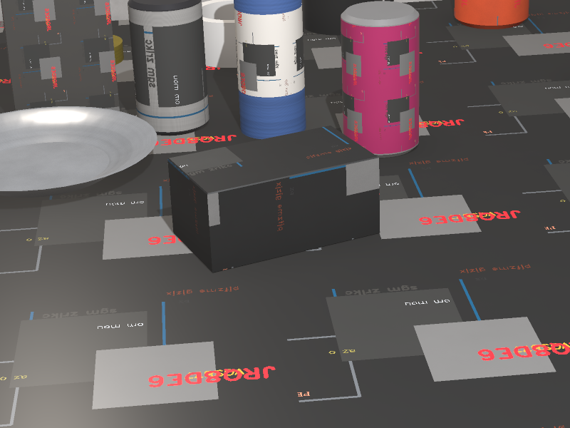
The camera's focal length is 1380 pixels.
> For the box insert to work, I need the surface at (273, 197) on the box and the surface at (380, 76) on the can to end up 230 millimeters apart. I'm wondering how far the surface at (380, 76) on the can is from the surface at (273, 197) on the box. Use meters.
About 0.209 m.
